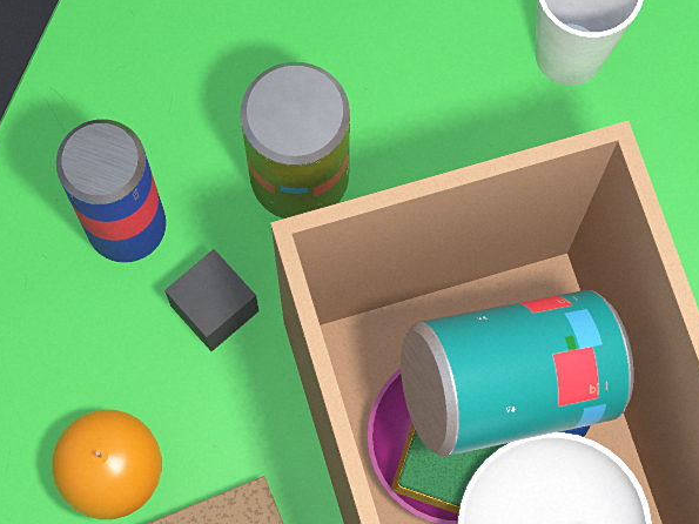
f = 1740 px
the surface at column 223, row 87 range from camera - 1.17 meters.
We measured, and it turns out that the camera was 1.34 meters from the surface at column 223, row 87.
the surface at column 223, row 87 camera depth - 1.34 meters.
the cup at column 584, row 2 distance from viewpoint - 1.32 meters.
